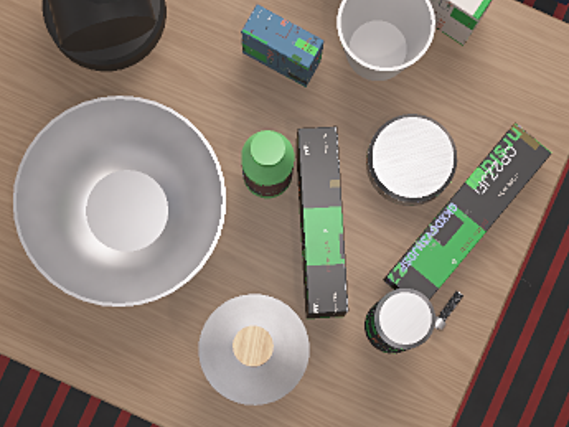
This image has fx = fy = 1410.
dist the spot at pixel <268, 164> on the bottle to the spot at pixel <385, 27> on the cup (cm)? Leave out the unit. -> 24
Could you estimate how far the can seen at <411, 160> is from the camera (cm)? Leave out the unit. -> 133.6
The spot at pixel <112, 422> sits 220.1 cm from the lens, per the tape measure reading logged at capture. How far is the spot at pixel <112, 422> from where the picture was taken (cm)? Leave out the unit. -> 220.1
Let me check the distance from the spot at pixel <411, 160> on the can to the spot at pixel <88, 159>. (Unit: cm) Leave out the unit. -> 30.8
